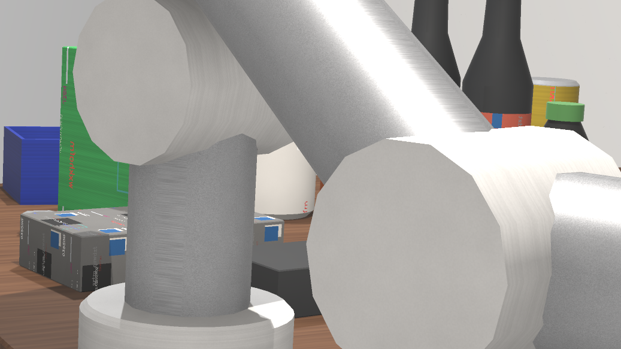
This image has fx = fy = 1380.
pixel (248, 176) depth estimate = 0.755 m
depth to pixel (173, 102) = 0.704 m
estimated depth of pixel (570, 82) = 1.483 m
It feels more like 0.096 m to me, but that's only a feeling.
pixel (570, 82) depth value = 1.483 m
